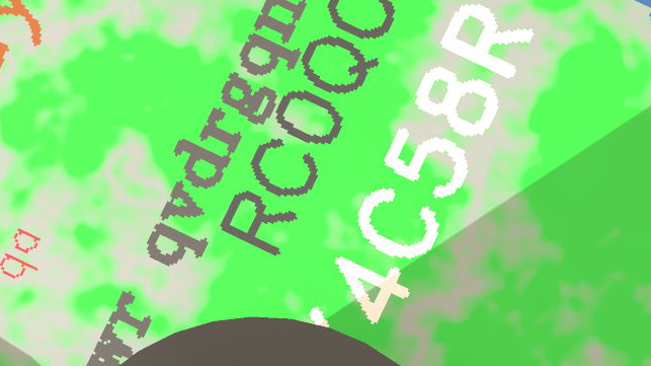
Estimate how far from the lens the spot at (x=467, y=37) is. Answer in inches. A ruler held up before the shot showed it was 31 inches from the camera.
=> 31
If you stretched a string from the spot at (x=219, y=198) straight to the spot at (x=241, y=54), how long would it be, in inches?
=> 2
